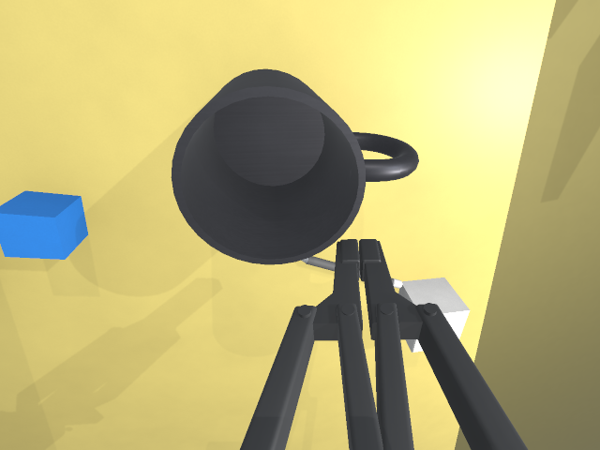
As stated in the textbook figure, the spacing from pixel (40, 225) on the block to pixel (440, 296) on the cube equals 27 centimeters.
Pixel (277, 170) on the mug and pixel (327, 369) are 22 centimeters apart.
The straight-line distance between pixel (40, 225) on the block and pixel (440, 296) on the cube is 27 centimeters.
